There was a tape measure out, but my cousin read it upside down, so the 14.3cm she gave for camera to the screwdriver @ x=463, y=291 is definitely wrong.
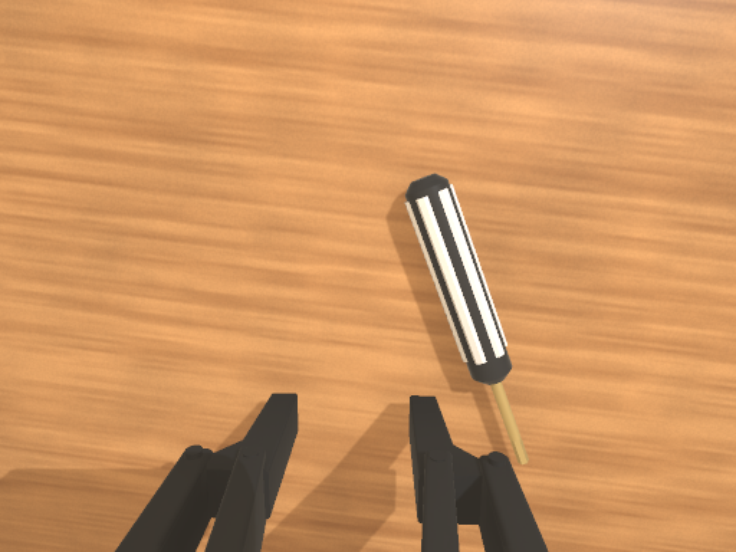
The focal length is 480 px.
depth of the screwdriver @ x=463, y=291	15cm
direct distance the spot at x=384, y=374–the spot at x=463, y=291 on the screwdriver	4.6cm
